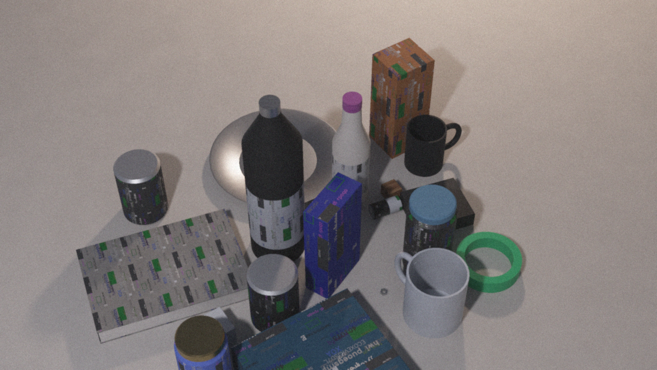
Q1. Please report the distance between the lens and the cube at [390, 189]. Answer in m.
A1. 1.62 meters

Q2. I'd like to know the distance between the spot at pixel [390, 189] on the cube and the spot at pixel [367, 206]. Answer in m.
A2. 0.05 meters

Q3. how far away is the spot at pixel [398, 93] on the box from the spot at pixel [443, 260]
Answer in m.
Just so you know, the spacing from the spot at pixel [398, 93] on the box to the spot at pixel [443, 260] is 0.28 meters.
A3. 0.28 meters

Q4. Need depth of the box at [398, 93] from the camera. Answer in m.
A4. 1.5 meters

